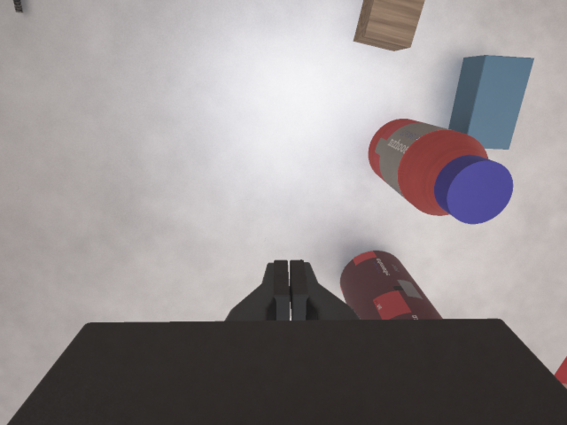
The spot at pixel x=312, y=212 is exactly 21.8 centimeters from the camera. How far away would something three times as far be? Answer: That comes to 65.4 centimeters.
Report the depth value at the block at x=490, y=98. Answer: 17.8 centimeters from the camera.
